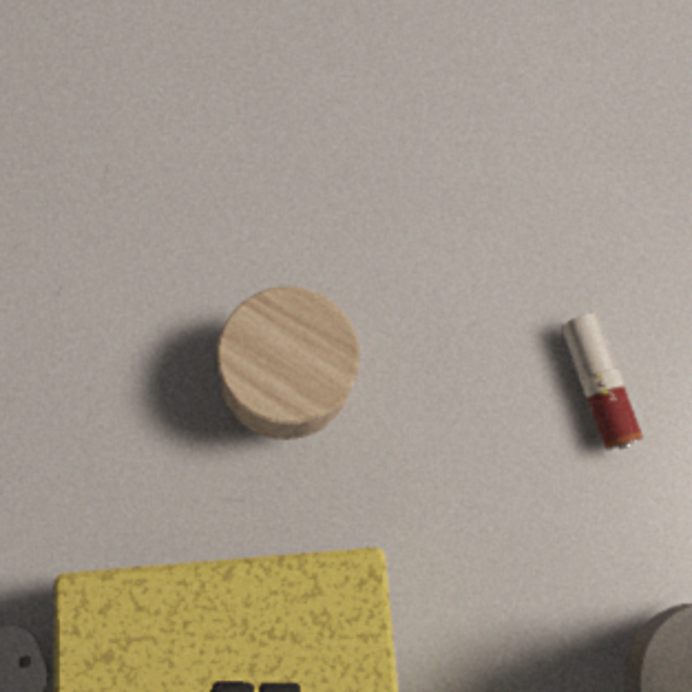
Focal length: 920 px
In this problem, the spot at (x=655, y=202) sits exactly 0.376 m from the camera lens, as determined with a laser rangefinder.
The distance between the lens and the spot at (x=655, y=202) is 0.376 m.
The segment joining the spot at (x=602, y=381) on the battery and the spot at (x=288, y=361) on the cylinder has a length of 0.117 m.
